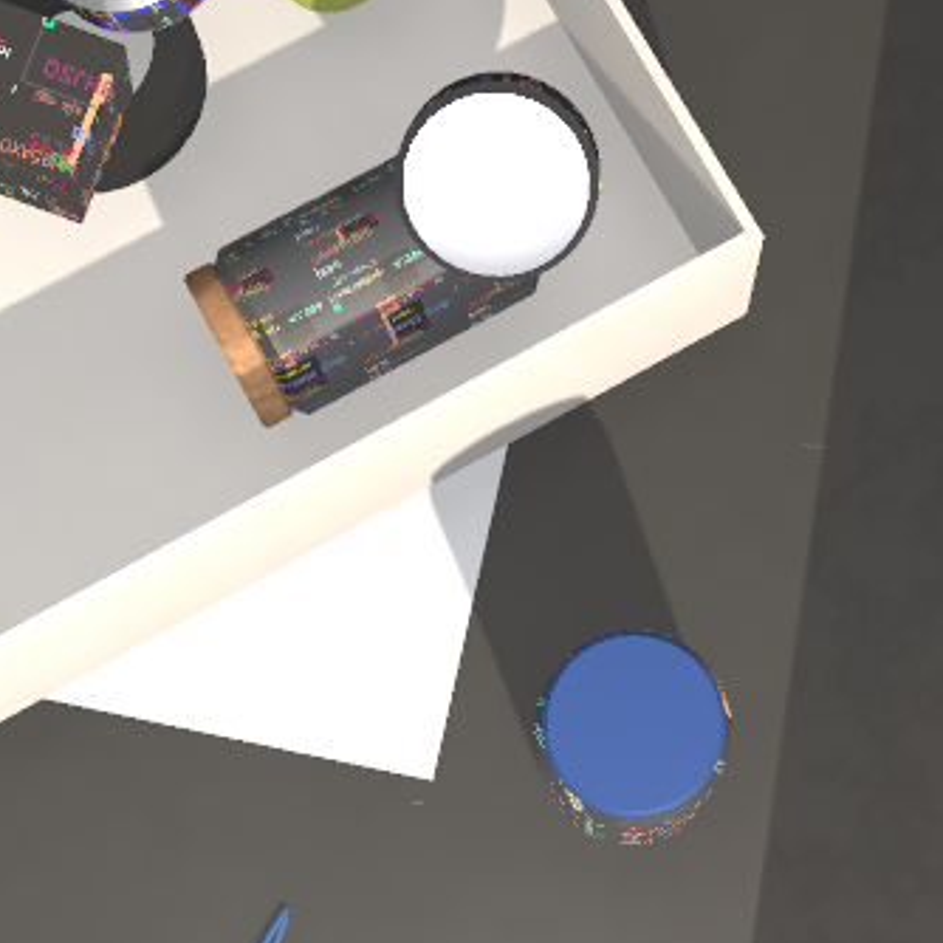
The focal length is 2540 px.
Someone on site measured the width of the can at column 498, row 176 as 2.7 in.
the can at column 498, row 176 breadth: 2.7 in
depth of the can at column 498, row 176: 33.7 in
